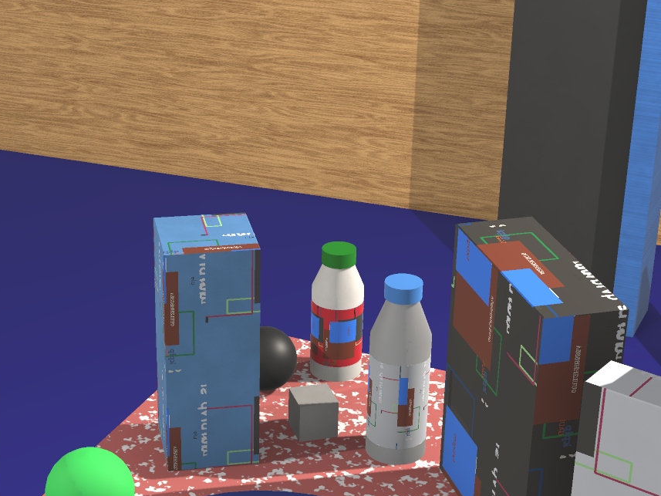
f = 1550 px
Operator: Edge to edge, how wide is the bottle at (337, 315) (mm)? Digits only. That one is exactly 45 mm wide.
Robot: 45
